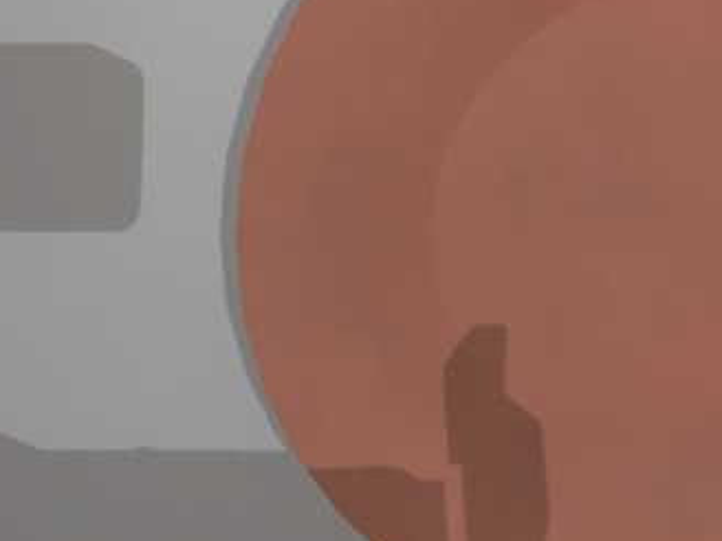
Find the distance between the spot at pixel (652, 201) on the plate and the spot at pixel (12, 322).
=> 5.5 inches
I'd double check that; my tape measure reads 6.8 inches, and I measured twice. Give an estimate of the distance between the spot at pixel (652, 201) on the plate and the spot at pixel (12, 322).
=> 6.8 inches
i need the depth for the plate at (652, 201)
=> 11.4 inches
